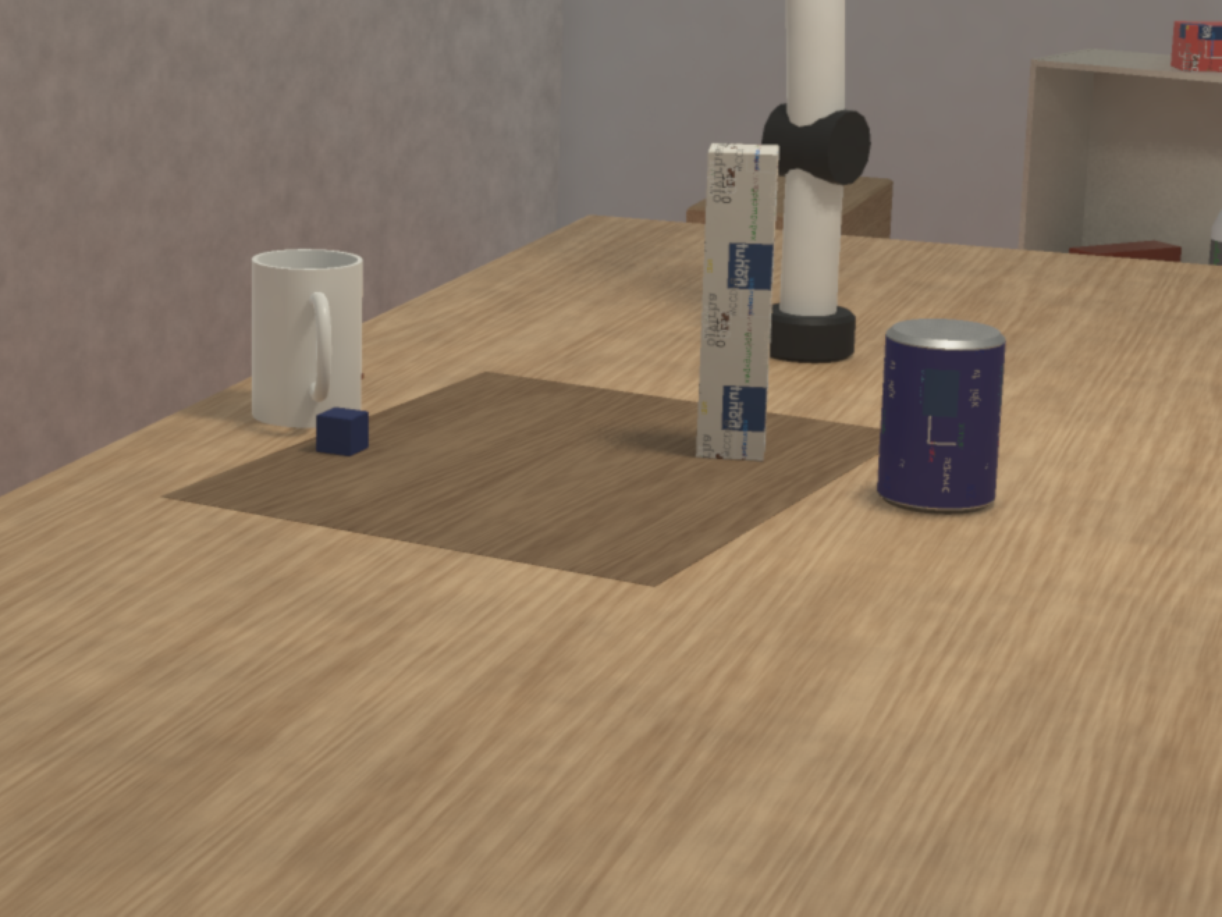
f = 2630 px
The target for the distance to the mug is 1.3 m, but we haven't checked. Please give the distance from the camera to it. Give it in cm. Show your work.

Real span ≈ 7.4 cm
Edges: (252, 338), (361, 338)
Apparent span = 361 - 252 = 109 px
Distance = focal length · real span / apparent span = 2630 · 7.4 / 109 = 178.6 cm
